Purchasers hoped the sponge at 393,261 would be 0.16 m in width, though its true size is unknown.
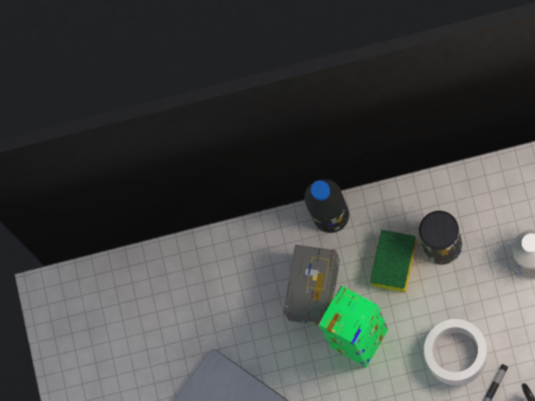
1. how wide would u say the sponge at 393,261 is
0.06 m
